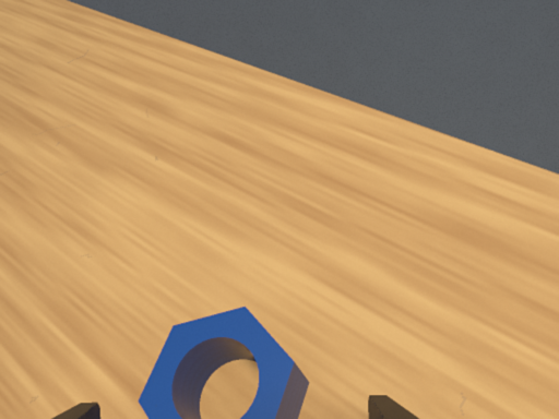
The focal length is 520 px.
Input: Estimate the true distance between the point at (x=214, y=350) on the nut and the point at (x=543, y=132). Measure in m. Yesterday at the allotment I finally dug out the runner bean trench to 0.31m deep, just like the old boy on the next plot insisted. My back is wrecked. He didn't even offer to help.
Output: 1.328m
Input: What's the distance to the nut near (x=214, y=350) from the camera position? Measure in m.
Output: 0.153m
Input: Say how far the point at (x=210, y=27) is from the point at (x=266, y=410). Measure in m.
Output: 1.888m
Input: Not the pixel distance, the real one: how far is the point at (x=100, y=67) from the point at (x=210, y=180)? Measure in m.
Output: 0.109m
